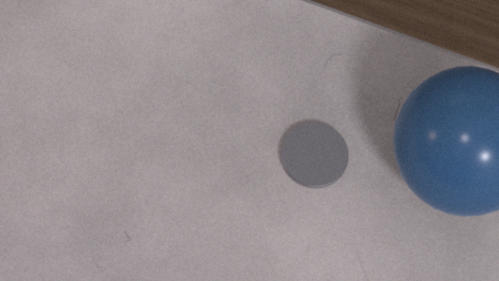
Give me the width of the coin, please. Approximately 2 centimetres.
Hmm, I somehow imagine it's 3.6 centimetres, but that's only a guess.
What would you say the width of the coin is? It measures about 2 centimetres.
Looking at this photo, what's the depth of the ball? About 41.8 centimetres.
